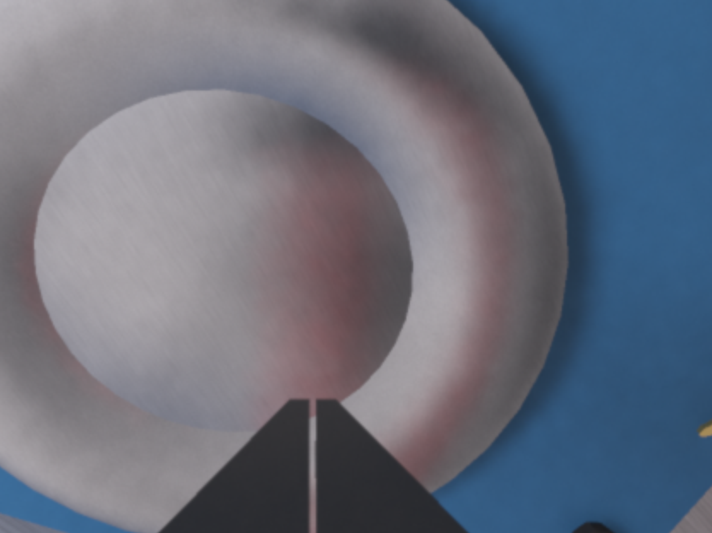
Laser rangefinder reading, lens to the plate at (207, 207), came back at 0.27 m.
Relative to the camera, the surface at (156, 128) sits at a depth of 0.254 m.
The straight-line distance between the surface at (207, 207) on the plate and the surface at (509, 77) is 0.143 m.
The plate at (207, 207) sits 0.27 m from the camera.
